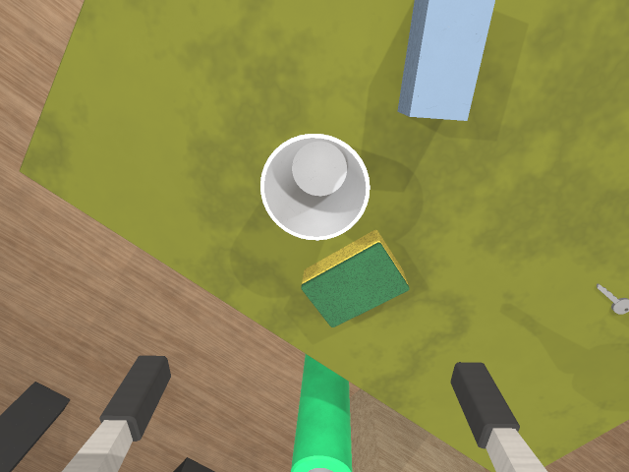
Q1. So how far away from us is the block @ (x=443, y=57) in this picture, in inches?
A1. 9.4 in.

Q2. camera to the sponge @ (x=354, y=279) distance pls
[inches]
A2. 13.3 in.

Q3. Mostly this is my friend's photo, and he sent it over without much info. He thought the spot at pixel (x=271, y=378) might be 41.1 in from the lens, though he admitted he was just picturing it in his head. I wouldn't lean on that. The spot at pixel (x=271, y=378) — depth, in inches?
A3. 59.6 in.

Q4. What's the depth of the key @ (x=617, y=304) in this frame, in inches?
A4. 14.5 in.

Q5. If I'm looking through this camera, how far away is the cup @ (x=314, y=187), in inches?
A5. 13.3 in.

